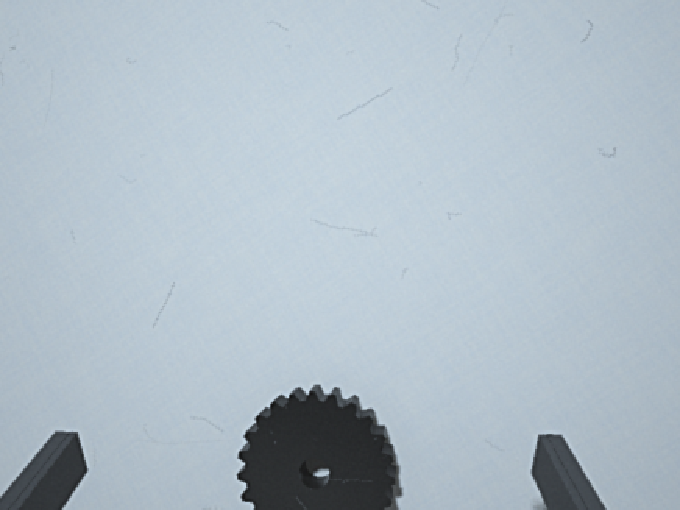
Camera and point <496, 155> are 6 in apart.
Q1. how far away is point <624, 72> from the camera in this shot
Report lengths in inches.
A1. about 5.8 in

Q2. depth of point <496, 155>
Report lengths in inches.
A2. 6 in

